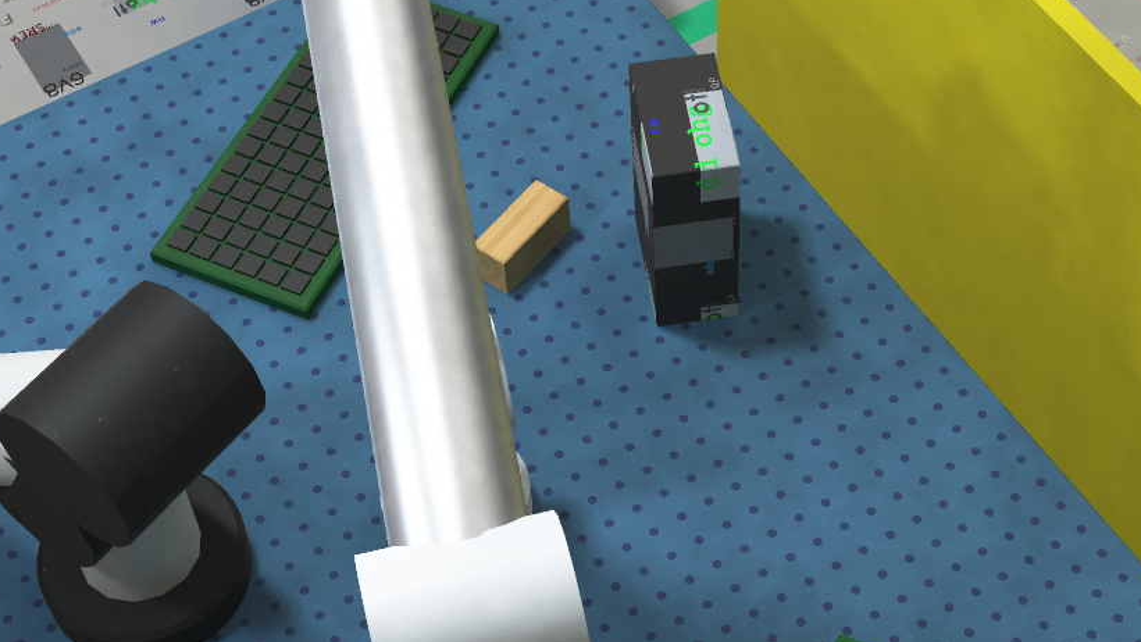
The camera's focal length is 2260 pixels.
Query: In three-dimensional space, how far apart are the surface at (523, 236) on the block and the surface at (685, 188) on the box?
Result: 0.17 m
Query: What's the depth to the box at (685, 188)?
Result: 1.47 m
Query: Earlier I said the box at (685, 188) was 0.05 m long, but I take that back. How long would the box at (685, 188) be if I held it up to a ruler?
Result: 0.19 m
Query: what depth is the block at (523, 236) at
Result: 1.6 m
